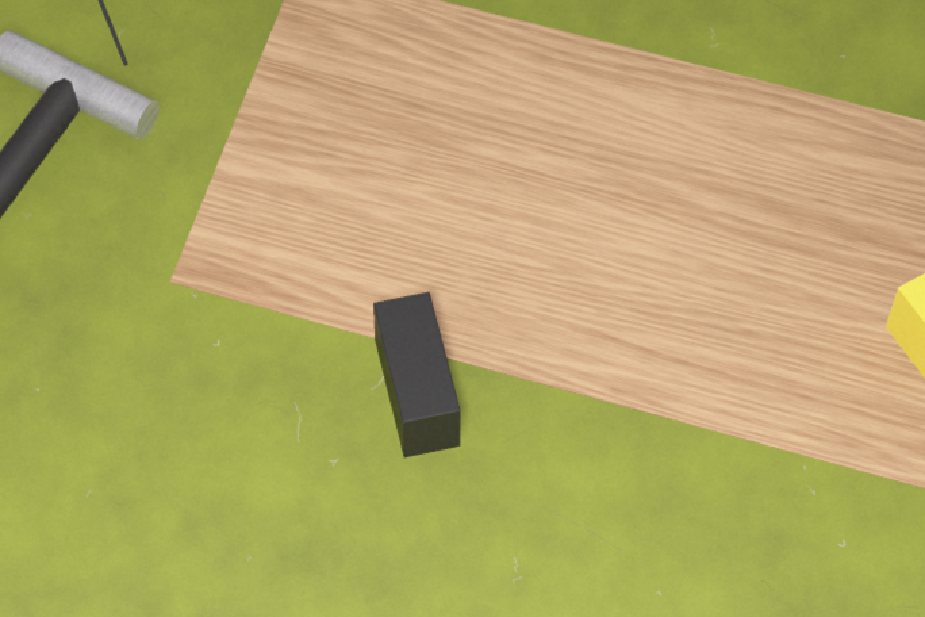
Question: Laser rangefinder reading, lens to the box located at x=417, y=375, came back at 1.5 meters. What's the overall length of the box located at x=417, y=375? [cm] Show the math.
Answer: Distance from the camera = 150.0 cm (your figure)
Edge pixels: (398, 298), (436, 450)
Apparent size = √((436 − 398)² + (450 − 298)²) = 157 px
Focal length ≈ 2560 px
True size = distance from the camera × apparent size ÷ focal length = 150.0 × 157 ÷ 2560 = 9.2 cm
